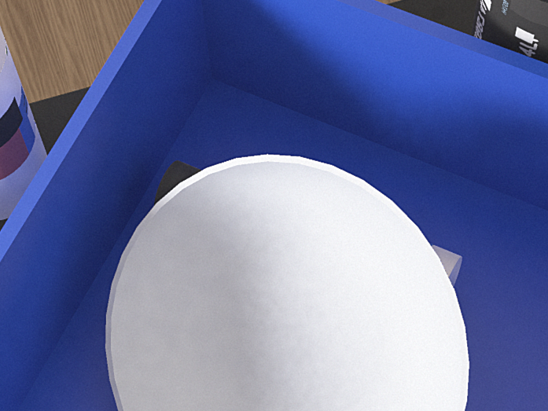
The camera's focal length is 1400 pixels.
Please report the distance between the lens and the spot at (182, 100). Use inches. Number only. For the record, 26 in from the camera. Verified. 26
